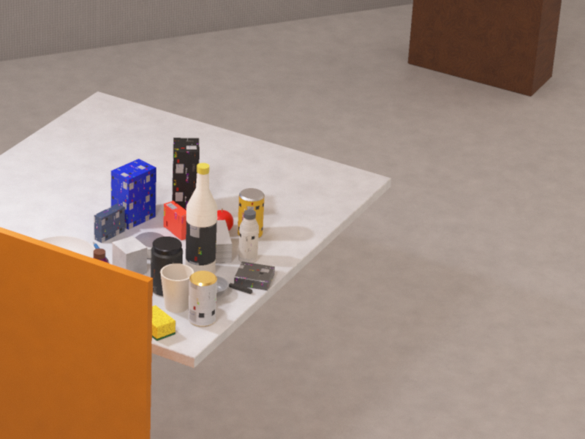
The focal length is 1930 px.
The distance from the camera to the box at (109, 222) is 493 cm.
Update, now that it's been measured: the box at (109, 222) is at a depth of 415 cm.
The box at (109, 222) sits 415 cm from the camera.
